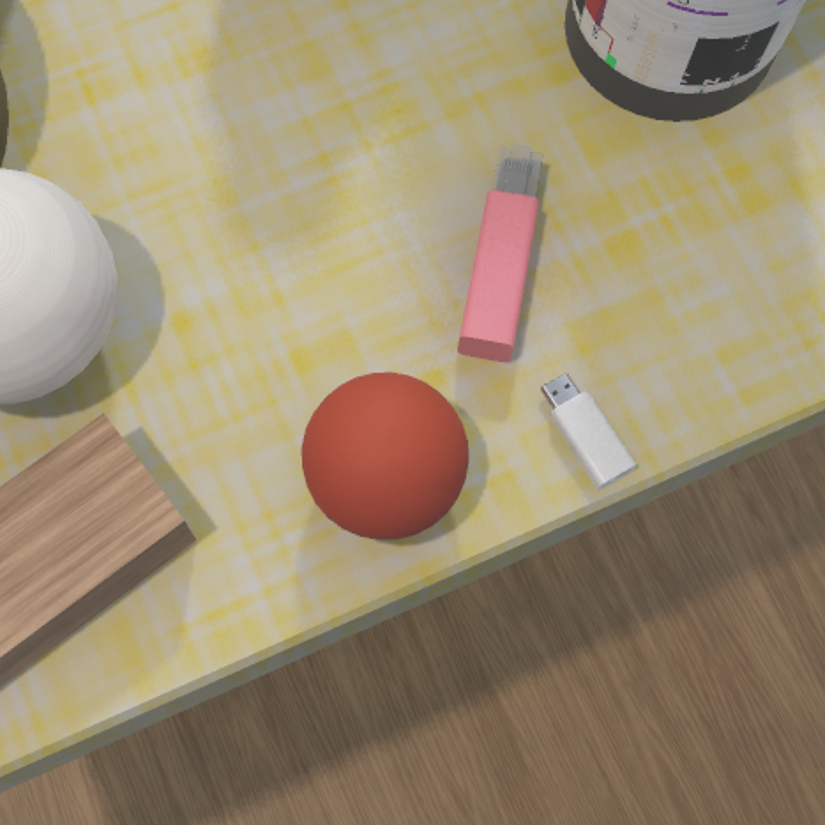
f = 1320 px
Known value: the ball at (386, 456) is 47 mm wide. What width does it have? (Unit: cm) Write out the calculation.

Real size = 4.7 cm (given)
There's nothing to calculate: the width is 4.7 cm.
